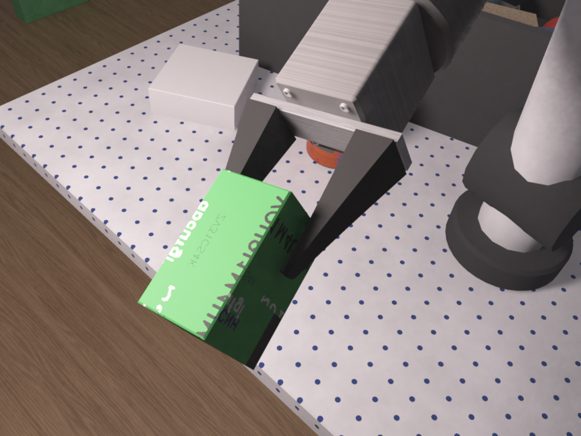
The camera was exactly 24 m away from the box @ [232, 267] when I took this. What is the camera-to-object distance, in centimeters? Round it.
That 24 m doesn't fit this picture. I'd estimate 24 cm.

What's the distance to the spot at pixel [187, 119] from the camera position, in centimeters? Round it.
73 cm

